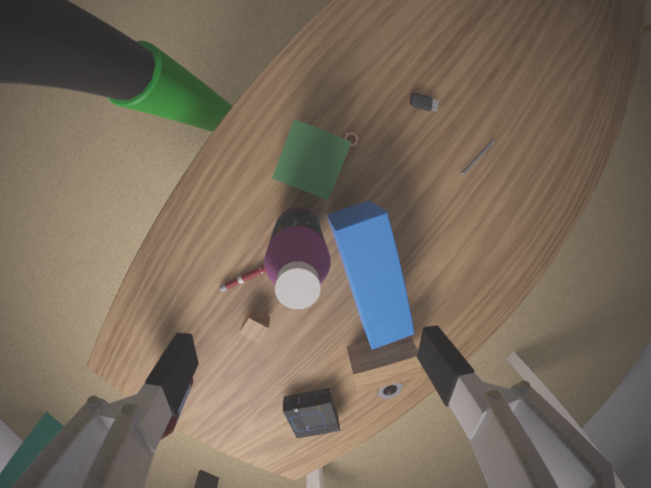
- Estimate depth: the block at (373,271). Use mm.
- Depth: 283 millimetres.
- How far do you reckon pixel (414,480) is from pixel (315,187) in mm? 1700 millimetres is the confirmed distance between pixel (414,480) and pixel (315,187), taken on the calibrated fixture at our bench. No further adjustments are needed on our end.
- 1700 millimetres, as you mentioned.
